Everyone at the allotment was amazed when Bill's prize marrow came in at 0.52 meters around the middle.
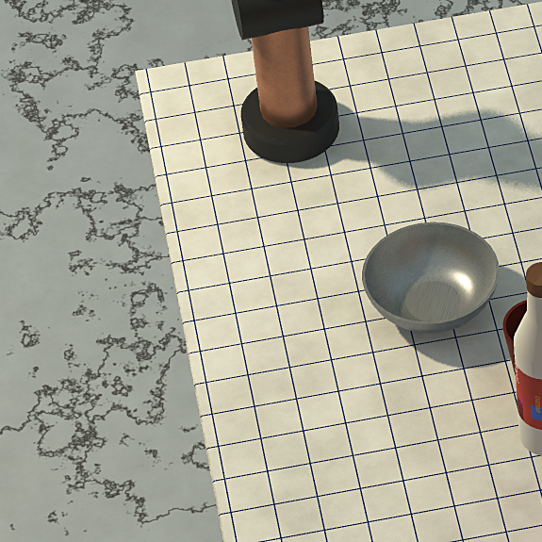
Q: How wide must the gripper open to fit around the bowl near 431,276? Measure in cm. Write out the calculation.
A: Distance from the camera ≈ 355.4 cm
Edges: (362, 277), (498, 277)
Apparent span = 498 − 362 = 136 px
Focal length ≈ 3530 px
True span = distance from the camera × apparent span / focal length = 355.4 × 136 / 3530 = 13.7 cm
